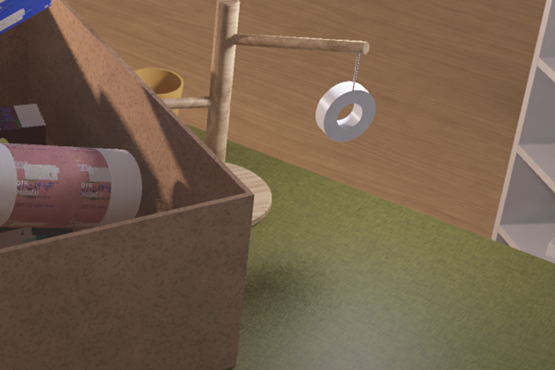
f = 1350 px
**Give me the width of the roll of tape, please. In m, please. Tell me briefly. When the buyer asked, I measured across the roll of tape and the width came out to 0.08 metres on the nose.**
0.08 metres

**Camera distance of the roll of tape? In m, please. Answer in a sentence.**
That's 1.88 metres.

